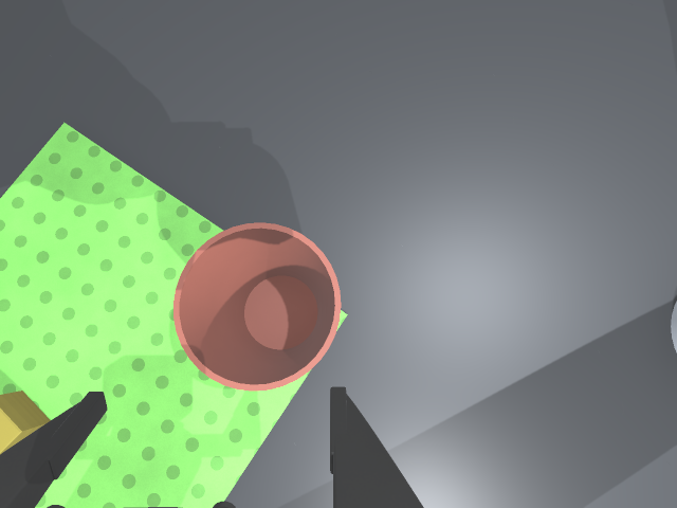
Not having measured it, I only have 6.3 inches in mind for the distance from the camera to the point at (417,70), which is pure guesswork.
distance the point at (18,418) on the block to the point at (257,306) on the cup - 6.5 inches
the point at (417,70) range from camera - 13.9 inches
